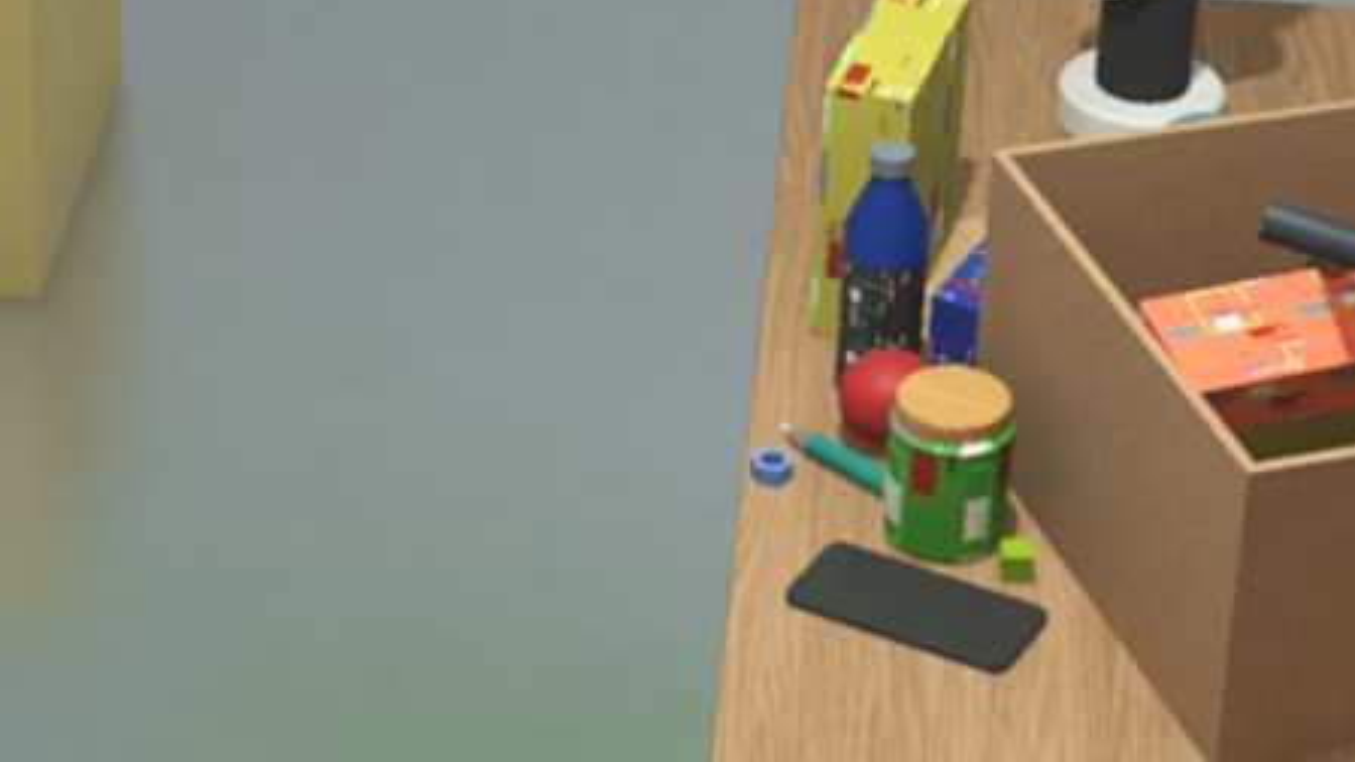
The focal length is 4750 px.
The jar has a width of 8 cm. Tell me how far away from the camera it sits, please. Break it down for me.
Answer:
Physical size ≈ 8.0 cm (as stated)
Edges: (887, 459), (1007, 468)
Size in the image = sqrt((1007 - 887)^2 + (468 - 459)^2) = 120 px
Depth = focal length * physical size / size in the image = 4750 * 8.0 / 120 = 316.7 cm
